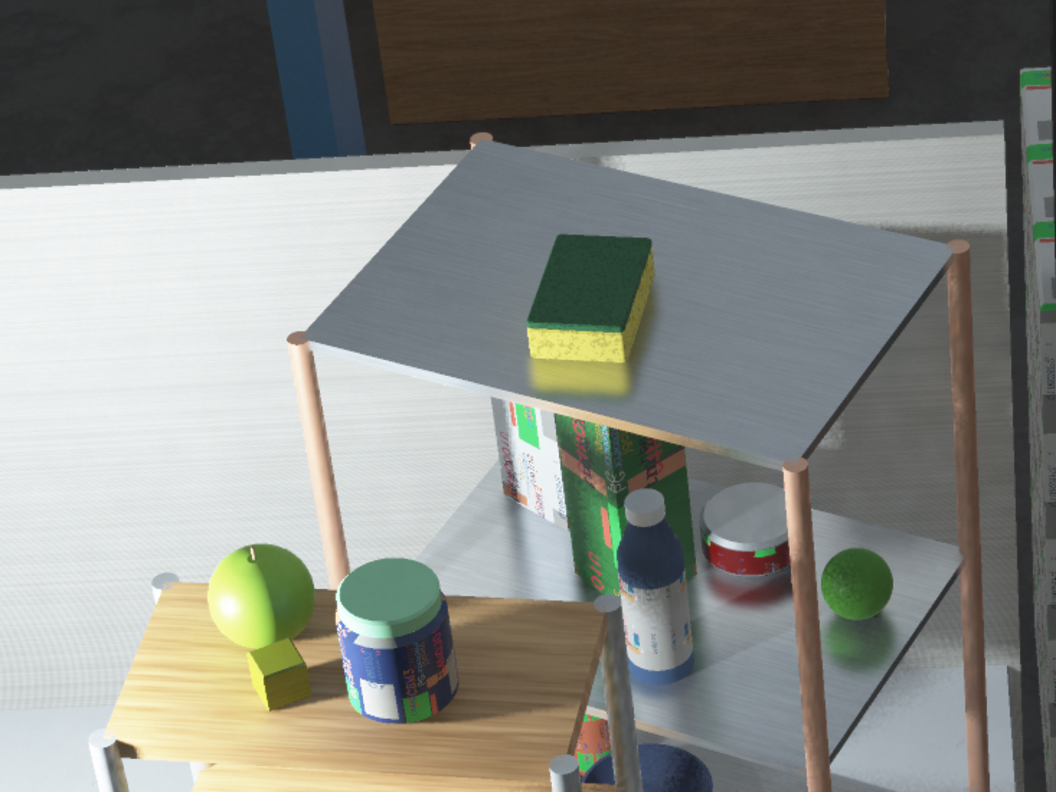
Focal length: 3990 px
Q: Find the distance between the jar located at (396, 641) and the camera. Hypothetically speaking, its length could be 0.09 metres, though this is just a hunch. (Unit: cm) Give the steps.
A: True size ≈ 11.3 cm
Endpoints: (382, 558), (409, 722)
Size in pixels = √((409 − 382)² + (722 − 558)²) = 166 px
Depth = focal length × true size ÷ size in pixels = 3990 × 11.3 ÷ 166 = 271.6 cm
